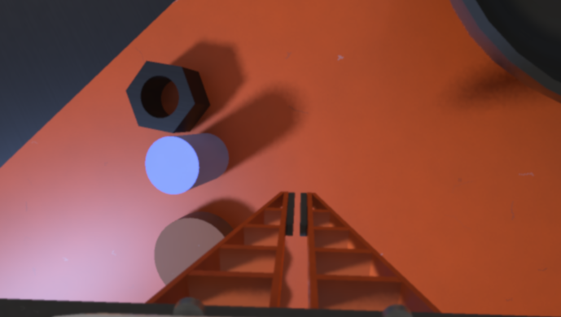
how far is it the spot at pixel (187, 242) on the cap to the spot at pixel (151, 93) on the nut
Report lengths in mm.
78
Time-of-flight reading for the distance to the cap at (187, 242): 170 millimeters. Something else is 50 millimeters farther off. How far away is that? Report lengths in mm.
220
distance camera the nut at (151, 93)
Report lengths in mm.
169
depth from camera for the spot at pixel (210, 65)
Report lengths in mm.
169
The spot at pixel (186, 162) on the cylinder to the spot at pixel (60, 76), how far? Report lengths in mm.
107
